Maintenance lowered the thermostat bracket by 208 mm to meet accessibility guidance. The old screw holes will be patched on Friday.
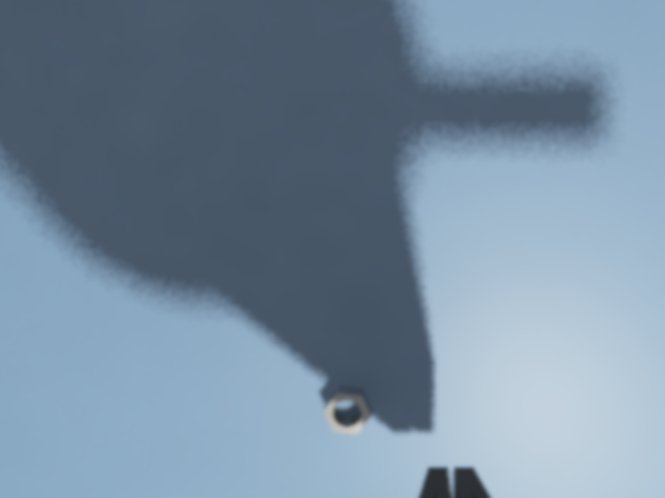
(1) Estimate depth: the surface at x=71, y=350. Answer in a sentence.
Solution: Measured from the camera, the surface at x=71, y=350 is 161 mm away.
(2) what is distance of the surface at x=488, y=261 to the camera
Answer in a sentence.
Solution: The depth at the surface at x=488, y=261 is 147 mm.
